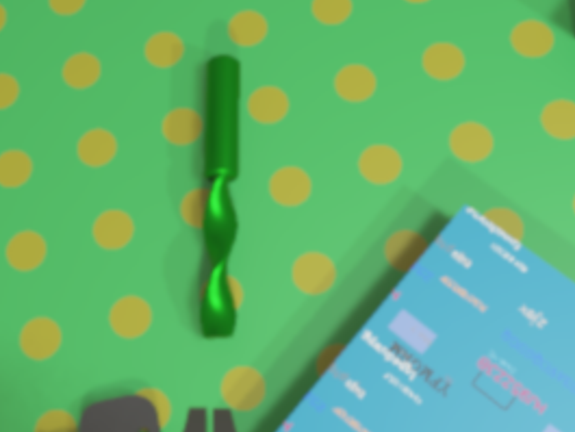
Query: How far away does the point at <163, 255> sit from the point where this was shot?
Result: 25.5 cm
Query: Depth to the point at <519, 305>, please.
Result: 23.9 cm
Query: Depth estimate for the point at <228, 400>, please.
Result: 24.1 cm
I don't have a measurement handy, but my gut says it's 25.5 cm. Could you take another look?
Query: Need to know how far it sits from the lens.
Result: 24.1 cm
